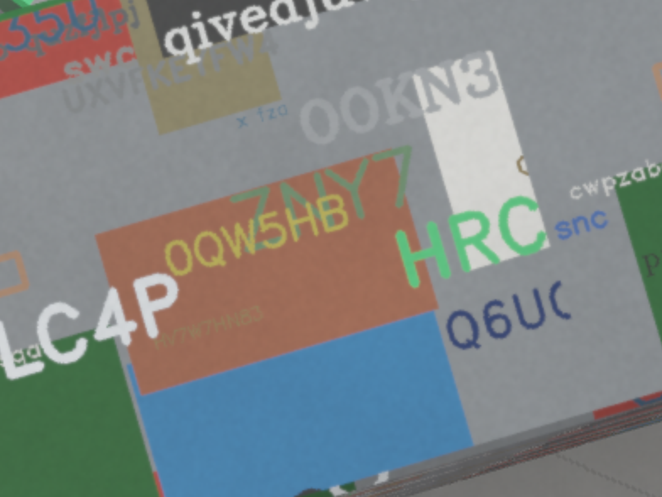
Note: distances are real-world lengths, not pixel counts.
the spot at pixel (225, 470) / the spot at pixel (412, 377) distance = 1.9 cm
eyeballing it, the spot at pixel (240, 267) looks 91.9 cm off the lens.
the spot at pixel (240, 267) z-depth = 40.4 cm
